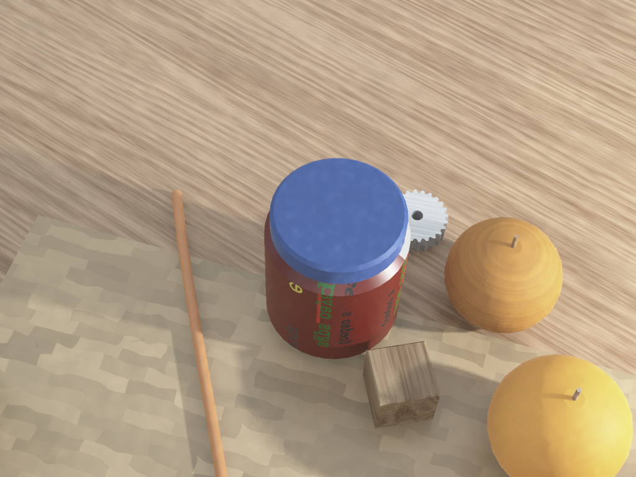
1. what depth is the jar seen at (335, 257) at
roughly 20.1 inches
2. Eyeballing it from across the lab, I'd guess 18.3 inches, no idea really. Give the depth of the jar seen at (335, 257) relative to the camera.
roughly 20.1 inches
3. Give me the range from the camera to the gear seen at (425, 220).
roughly 24.7 inches
